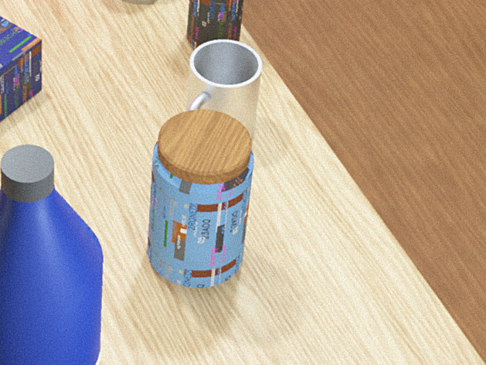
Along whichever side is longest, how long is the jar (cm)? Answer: 15.5 centimeters or so.
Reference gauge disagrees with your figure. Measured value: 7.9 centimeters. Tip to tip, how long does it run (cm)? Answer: It's 7.9 centimeters long.
